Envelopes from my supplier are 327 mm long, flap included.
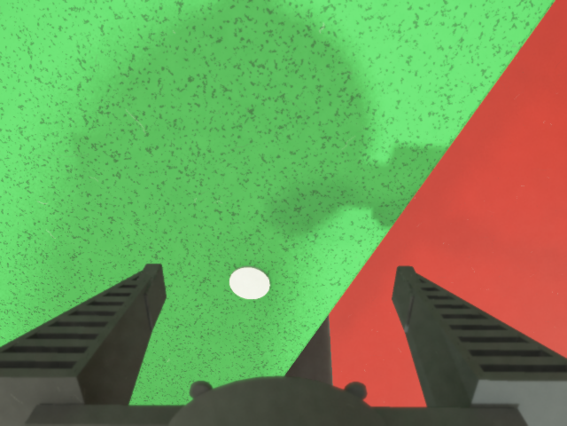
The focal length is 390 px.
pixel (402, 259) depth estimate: 1077 mm
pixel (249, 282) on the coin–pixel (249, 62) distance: 127 mm
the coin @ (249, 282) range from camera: 239 mm
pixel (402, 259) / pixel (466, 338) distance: 1011 mm
